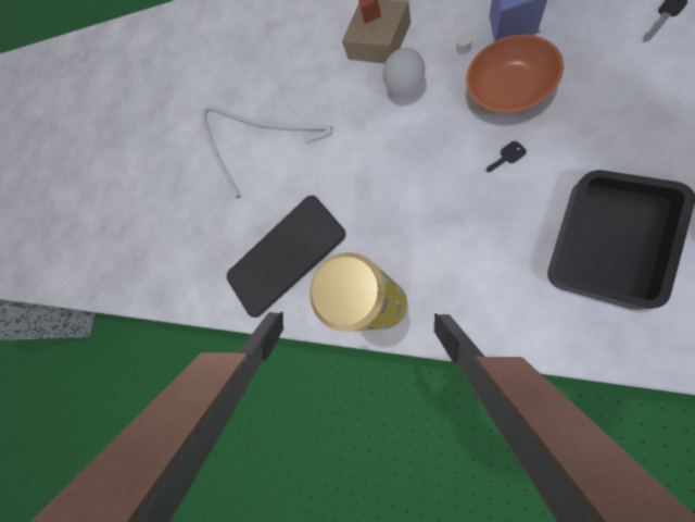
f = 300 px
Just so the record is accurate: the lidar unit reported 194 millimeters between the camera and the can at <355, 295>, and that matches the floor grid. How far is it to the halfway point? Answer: 97 millimeters
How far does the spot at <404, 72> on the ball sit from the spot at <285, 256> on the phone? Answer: 243 millimeters
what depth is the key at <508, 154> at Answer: 310 millimeters
